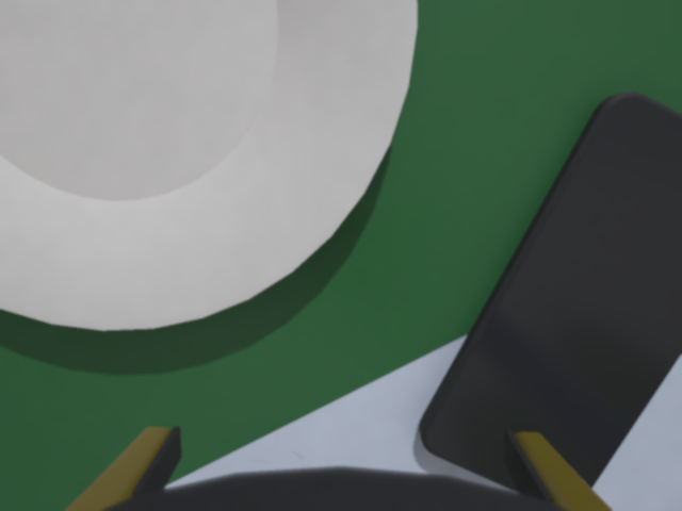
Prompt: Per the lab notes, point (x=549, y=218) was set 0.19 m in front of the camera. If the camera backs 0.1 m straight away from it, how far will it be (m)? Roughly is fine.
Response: 0.29 m.

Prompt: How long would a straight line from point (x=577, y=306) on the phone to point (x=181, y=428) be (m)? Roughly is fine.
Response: 0.18 m.

